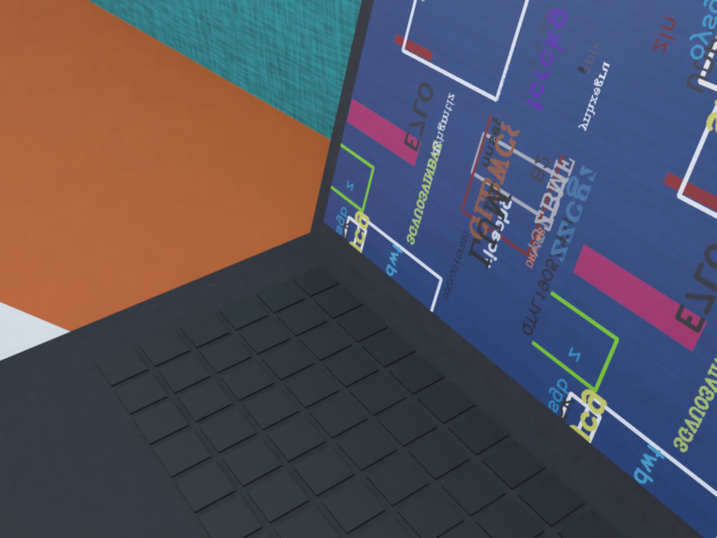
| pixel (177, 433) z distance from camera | 33 centimetres |
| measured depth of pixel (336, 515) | 29 centimetres |
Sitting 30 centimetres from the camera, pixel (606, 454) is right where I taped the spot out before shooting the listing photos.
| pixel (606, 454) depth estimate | 30 centimetres |
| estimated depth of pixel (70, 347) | 37 centimetres |
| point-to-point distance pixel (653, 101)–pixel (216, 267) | 23 centimetres |
